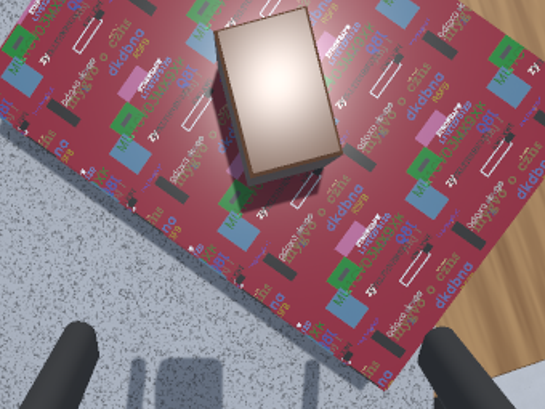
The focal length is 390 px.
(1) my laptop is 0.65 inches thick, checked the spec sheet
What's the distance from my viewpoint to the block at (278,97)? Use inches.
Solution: 5.9 inches
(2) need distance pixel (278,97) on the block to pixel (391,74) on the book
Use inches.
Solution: 2.7 inches
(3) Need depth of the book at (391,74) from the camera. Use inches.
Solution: 7.5 inches
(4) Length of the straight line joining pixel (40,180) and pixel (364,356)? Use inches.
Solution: 7.4 inches
